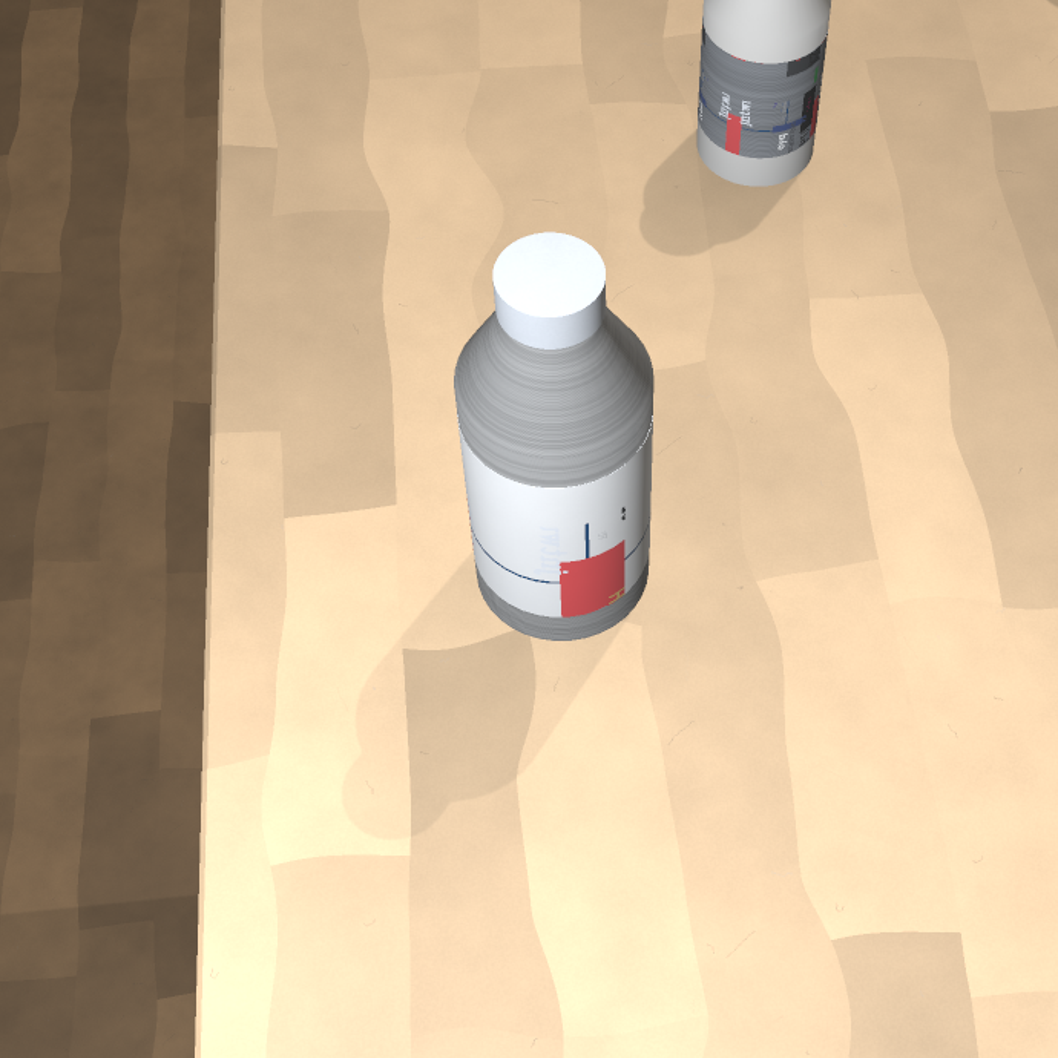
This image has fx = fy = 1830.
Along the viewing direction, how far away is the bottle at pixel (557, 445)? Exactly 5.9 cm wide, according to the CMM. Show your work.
True size ≈ 5.9 cm (your figure)
Edges: (460, 437), (652, 437)
Size in pixels = 652 - 460 = 192 px
Depth = focal length · true size / size in pixels = 1830 · 5.9 / 192 = 56.2 cm
